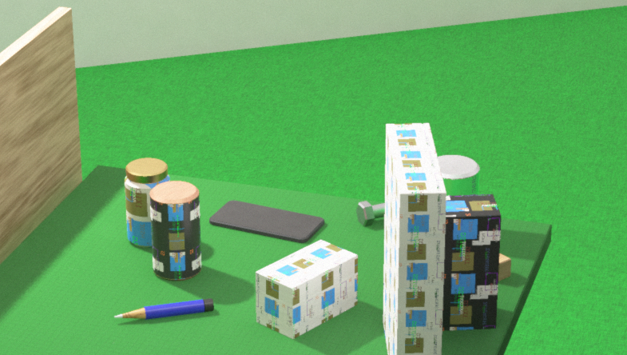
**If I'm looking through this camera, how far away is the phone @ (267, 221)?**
about 261 cm

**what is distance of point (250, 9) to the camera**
about 497 cm

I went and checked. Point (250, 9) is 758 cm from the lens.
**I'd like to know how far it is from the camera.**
758 cm

